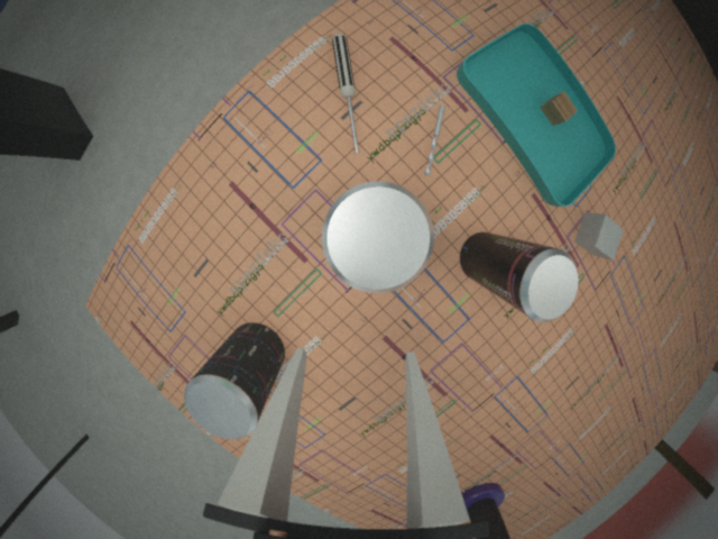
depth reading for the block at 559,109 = 246 millimetres
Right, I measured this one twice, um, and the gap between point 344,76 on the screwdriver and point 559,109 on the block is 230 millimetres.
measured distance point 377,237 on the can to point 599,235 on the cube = 267 millimetres
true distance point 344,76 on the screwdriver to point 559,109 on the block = 230 millimetres
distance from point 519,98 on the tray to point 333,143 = 215 millimetres
